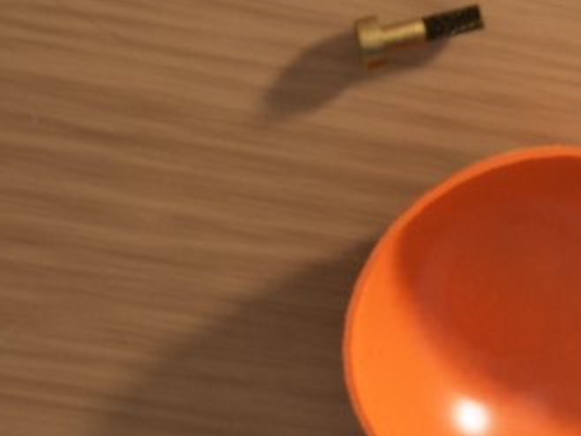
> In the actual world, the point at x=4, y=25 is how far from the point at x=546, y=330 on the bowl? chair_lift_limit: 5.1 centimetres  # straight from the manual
It comes to 23.5 centimetres.
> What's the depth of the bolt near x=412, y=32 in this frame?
Roughly 33.6 centimetres from the viewpoint.
